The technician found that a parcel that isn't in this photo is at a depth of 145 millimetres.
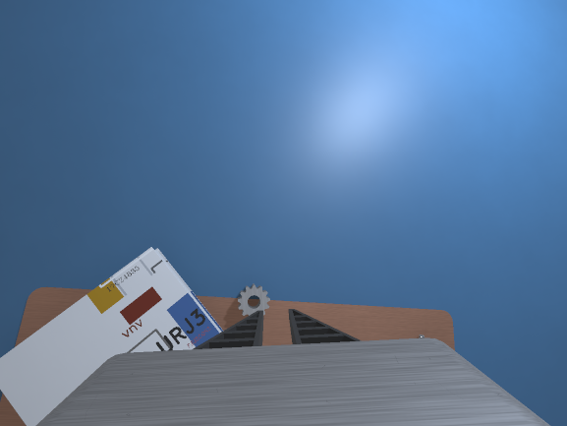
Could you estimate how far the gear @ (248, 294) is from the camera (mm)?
223 mm
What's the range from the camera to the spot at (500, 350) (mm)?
271 mm
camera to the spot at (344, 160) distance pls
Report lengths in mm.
287 mm
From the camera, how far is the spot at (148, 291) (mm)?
206 mm
